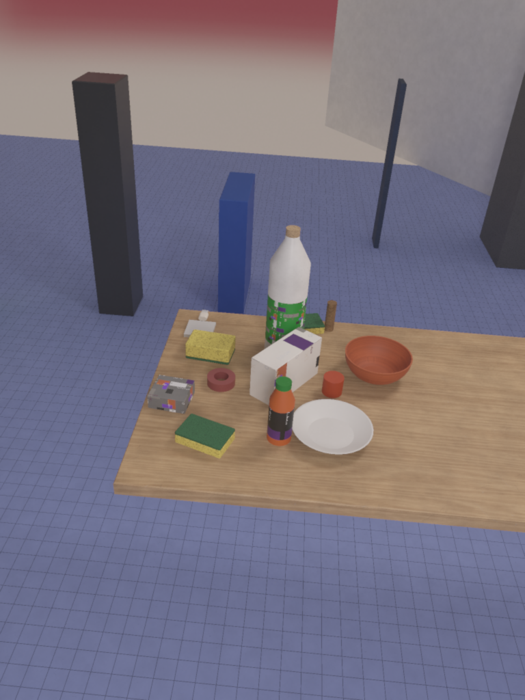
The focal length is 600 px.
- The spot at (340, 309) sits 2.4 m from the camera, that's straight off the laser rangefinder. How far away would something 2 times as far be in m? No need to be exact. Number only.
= 4.8
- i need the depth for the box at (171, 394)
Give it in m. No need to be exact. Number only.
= 0.9
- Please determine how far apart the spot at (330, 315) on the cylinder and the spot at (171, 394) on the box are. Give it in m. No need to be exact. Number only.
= 0.3
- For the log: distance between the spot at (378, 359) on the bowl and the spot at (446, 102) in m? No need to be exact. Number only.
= 3.2
